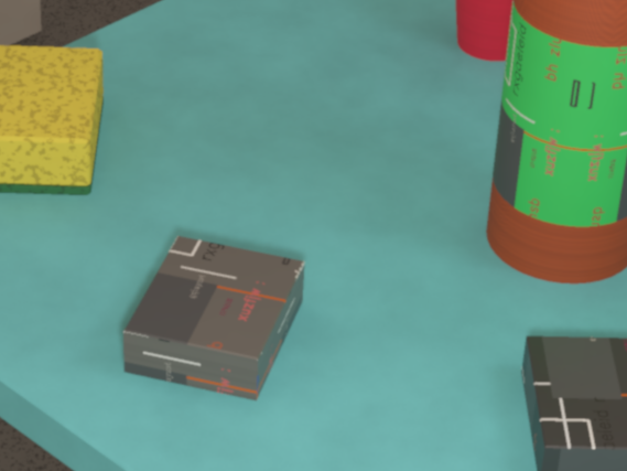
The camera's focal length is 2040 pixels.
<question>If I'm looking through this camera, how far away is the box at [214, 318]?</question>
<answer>41.9 in or so.</answer>
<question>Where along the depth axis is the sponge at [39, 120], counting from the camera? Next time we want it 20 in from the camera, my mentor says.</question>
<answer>About 46.8 in from the camera.</answer>
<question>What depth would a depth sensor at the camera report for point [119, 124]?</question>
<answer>49.7 in from the camera.</answer>
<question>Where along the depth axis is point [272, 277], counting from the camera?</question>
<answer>Looks like 43.1 in.</answer>
